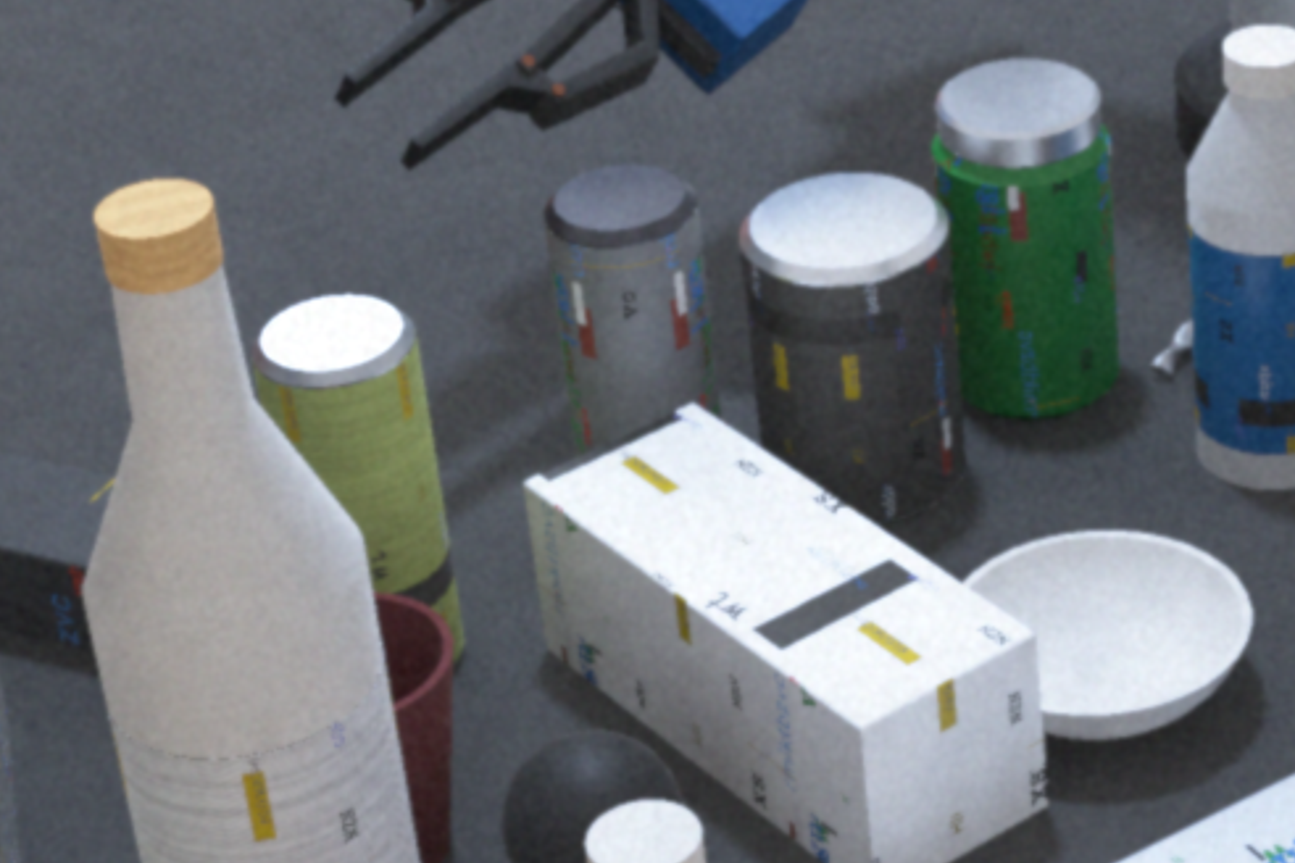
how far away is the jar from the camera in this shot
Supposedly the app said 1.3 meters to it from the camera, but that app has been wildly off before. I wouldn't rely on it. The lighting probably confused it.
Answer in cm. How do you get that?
Real size ≈ 13.4 cm
Edge pixels: (1016, 61), (1033, 419)
Size in pixels = √((1033 − 1016)² + (419 − 61)²) = 358 px
Focal length ≈ 3880 px
Distance = focal length × real size / size in pixels = 3880 × 13.4 / 358 = 145.2 cm
